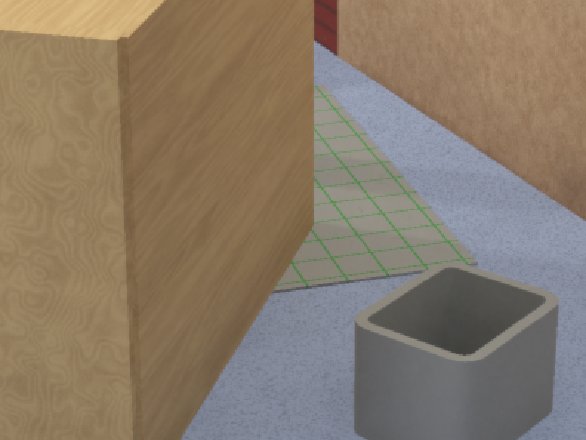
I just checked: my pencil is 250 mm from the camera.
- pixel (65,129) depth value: 1050 mm
